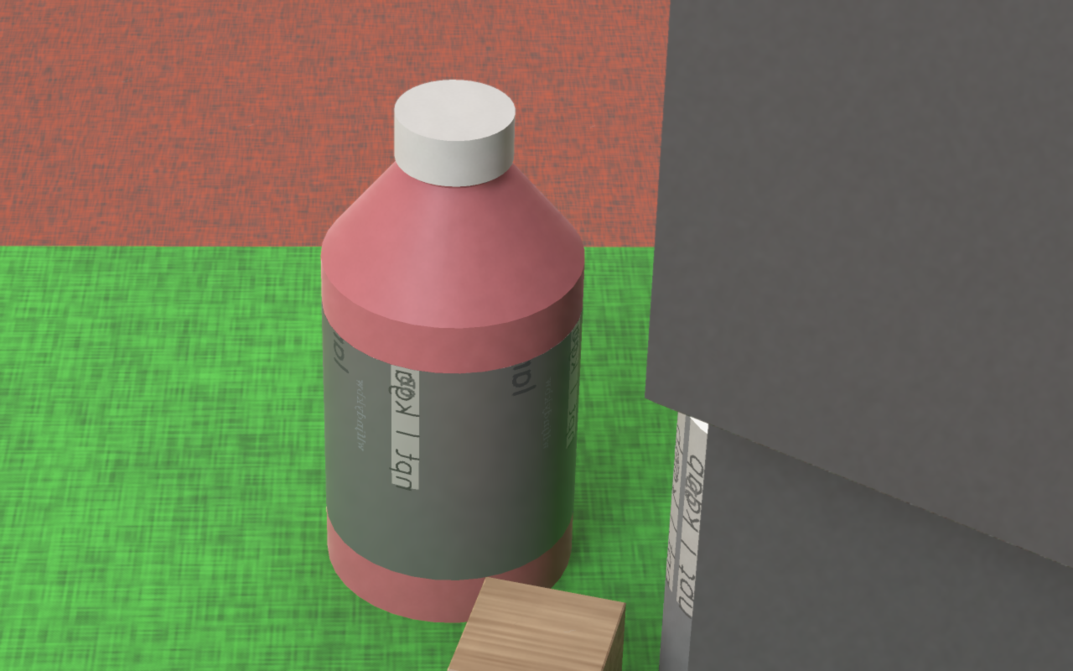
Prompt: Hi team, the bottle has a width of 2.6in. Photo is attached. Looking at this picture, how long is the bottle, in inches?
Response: 5.8

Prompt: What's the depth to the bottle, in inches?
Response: 25.4

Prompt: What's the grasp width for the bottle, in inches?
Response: 2.6

